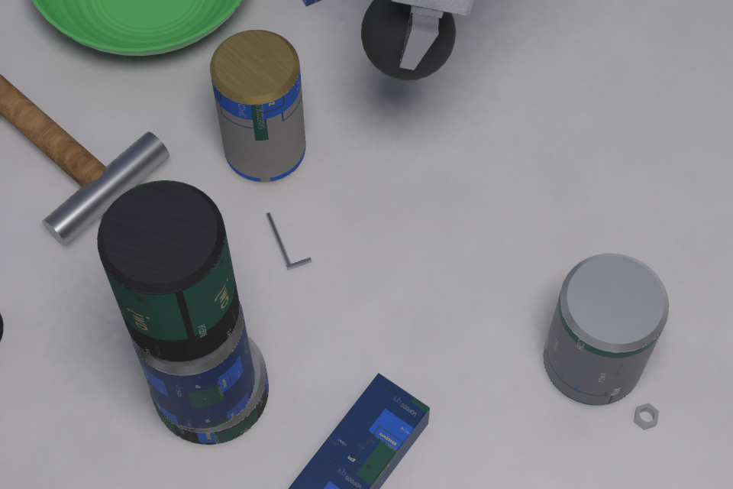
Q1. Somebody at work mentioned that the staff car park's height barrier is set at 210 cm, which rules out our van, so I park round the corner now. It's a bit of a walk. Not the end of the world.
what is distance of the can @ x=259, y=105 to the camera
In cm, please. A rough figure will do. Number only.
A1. 100

